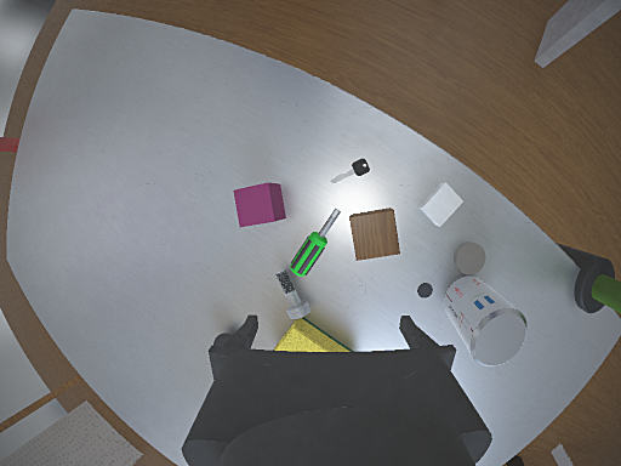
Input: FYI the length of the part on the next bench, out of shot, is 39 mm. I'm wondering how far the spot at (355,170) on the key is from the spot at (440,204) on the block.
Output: 112 mm
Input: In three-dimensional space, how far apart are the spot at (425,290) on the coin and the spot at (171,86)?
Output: 496 mm
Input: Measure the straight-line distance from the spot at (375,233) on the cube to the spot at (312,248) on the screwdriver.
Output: 82 mm
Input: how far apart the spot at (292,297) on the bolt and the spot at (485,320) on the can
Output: 233 mm
